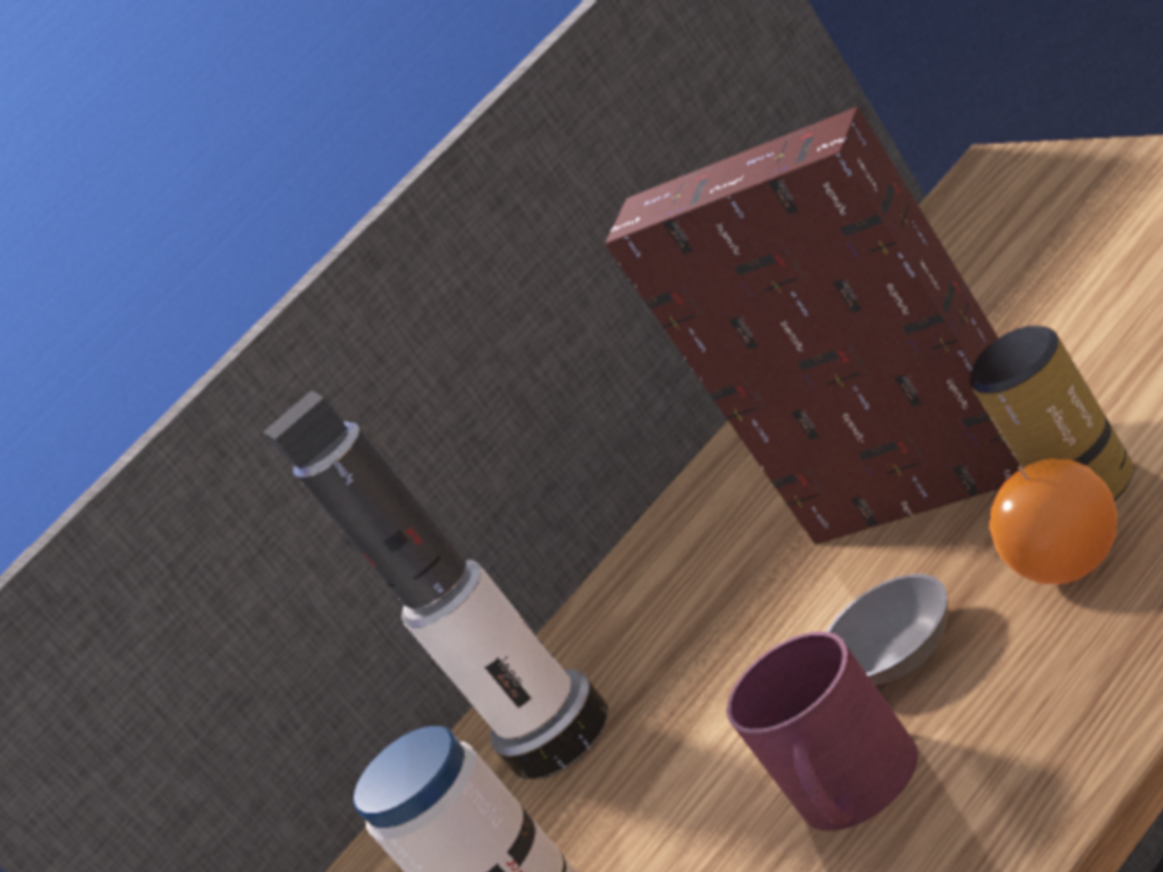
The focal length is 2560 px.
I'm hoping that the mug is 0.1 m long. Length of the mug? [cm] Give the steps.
Depth: about 161.7 cm
Edge pixels: (764, 653), (882, 810)
Span in the image = sqrt((882 - 764)^2 + (810 - 653)^2) = 196 px
True span = depth * span in the image / focal length = 161.7 * 196 / 2560 = 12.4 cm
